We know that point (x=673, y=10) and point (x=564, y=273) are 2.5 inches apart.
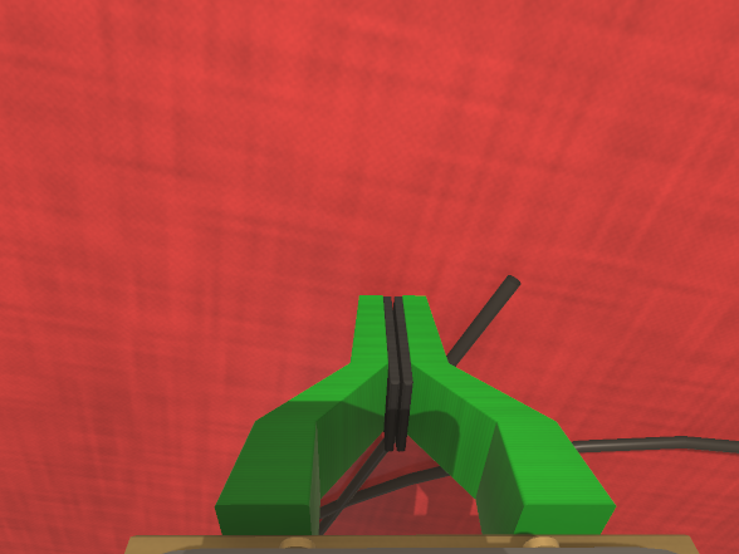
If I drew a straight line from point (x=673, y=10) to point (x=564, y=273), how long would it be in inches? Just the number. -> 2.5
